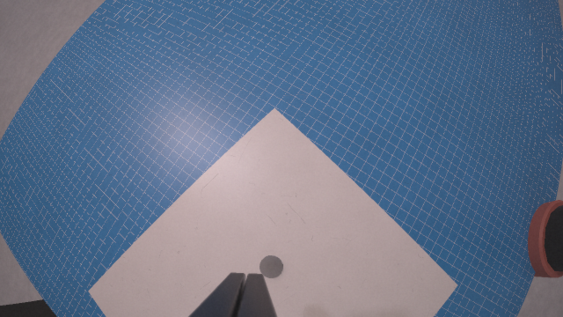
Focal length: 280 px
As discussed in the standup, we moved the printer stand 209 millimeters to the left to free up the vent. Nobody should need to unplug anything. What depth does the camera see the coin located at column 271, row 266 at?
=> approx. 223 millimeters
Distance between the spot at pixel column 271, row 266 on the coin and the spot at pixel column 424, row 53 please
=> approx. 277 millimeters
